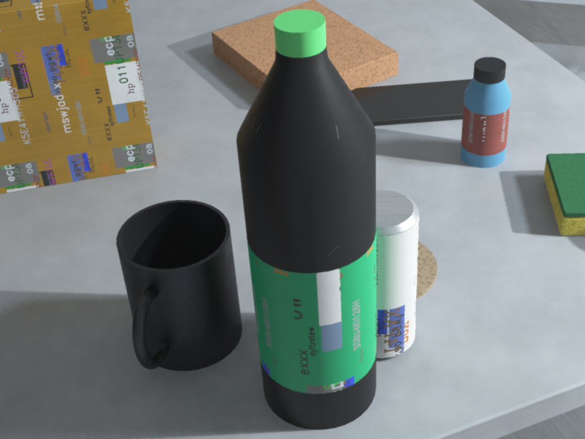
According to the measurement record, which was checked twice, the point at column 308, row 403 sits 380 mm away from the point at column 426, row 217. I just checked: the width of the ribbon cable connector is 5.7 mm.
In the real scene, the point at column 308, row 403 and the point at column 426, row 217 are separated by 380 mm, point to point.
